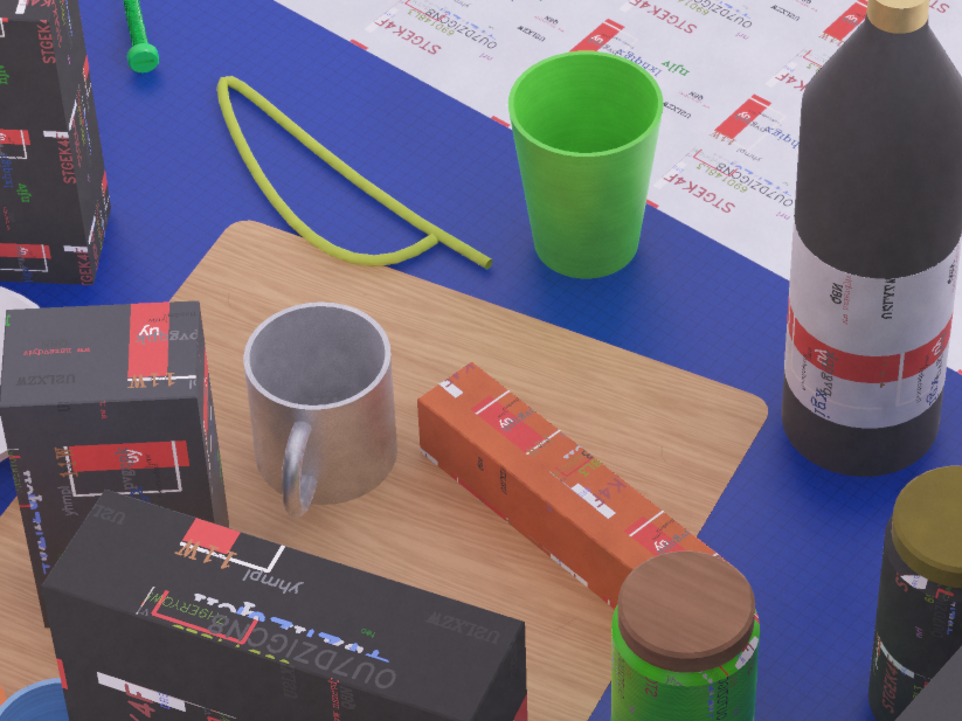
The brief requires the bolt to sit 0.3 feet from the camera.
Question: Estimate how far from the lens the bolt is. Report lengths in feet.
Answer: 6.4 feet

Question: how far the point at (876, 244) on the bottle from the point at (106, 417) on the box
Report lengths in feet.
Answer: 1.3 feet

